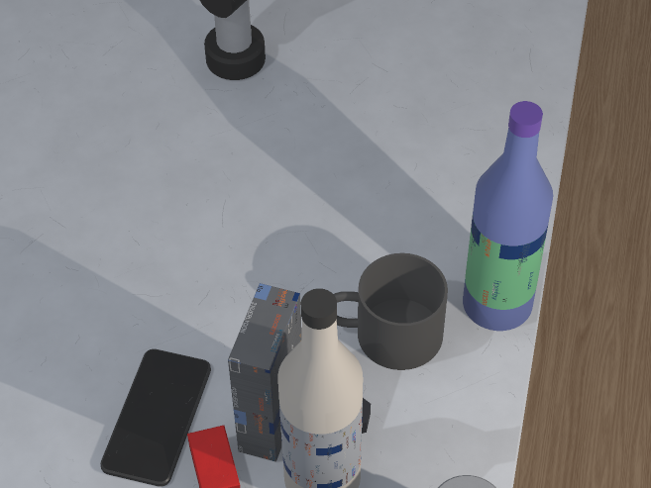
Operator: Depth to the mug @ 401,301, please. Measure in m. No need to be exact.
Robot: ~1.6 meters
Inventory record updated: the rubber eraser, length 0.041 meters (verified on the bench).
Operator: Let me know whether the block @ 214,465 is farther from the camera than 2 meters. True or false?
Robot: false
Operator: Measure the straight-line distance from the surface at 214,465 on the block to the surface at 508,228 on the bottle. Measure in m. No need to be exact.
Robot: ~0.4 meters
